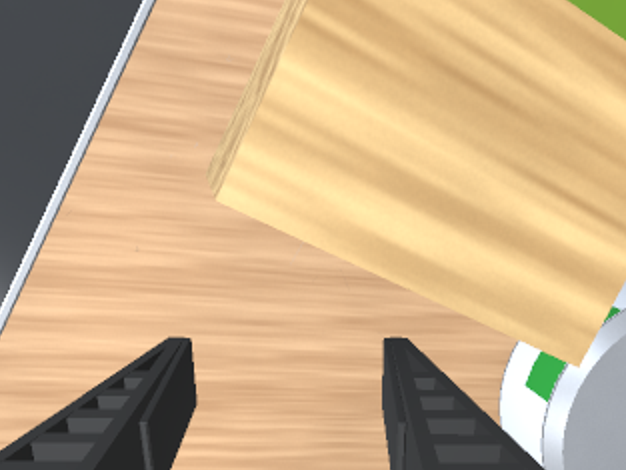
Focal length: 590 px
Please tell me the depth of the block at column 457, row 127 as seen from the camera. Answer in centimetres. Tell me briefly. Looks like 10 centimeters.
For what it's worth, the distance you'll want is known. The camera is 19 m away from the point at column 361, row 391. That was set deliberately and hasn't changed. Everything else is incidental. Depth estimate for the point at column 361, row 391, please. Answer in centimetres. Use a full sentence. It looks closer to 19 centimeters, so I'd double-check that 19 m.
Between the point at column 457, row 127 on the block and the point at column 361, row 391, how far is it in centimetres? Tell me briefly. Somewhere around 12 centimeters.
